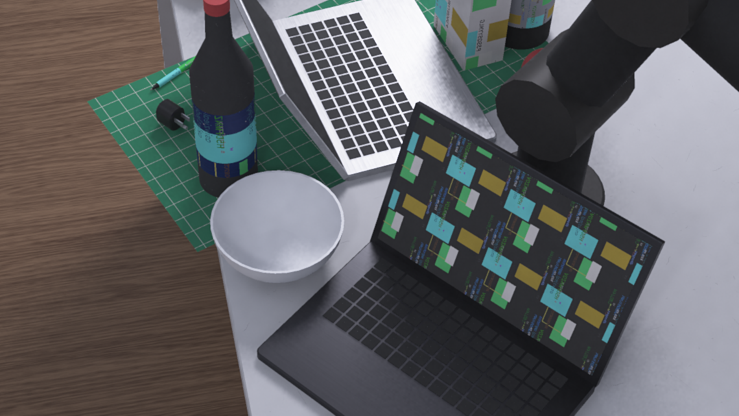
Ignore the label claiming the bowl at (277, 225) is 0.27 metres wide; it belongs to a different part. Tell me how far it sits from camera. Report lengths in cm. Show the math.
Actual size: about 15.9 cm
Edge pixels: (211, 226), (343, 226)
Apparent size = 343 - 211 = 132 px
Focal length: about 1320 px
Distance = focal length * actual size / apparent size = 1320 * 15.9 / 132 = 159.0 cm
